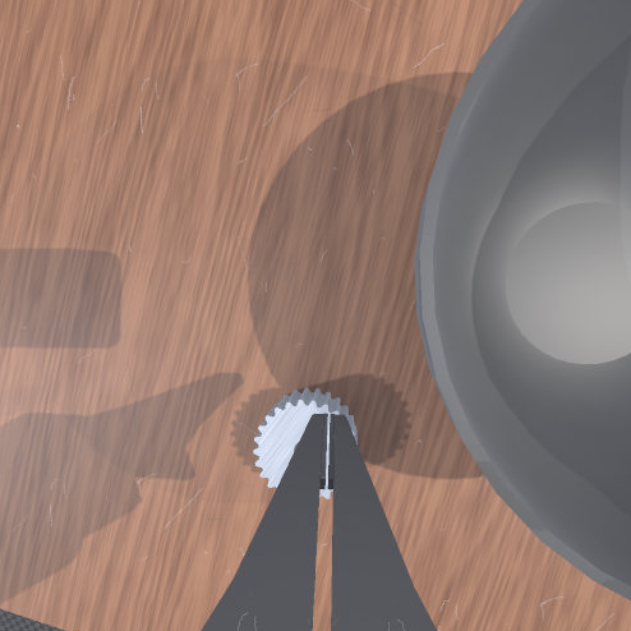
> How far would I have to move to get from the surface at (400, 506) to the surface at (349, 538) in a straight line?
Between the surface at (400, 506) and the surface at (349, 538), the distance is 4.2 inches.
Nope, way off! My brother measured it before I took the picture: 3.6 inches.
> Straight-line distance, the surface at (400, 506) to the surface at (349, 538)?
Taking depth into account, the surface at (400, 506) and the surface at (349, 538) are 3.6 inches apart.
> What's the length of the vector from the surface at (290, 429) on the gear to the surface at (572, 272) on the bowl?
Straight-line distance, the surface at (290, 429) on the gear to the surface at (572, 272) on the bowl: 4.6 inches.
